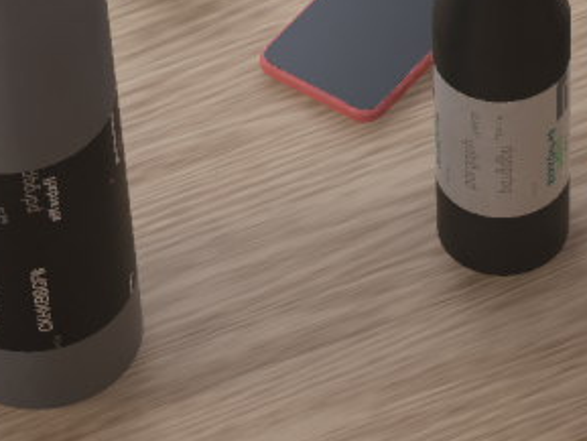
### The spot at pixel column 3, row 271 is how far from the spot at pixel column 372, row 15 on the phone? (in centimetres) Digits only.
29

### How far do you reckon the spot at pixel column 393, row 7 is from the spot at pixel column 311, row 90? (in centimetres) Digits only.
6

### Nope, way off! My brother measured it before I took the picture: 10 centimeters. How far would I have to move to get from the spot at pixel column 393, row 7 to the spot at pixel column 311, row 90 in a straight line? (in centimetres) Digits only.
10

